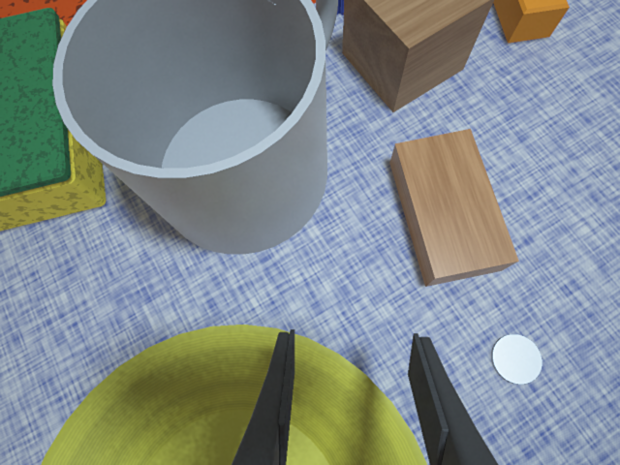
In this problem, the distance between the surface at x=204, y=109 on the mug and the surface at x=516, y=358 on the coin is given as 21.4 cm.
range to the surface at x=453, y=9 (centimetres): 20.4
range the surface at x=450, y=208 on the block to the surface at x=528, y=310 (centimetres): 6.4
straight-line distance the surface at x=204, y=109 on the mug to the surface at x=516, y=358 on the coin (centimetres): 21.4
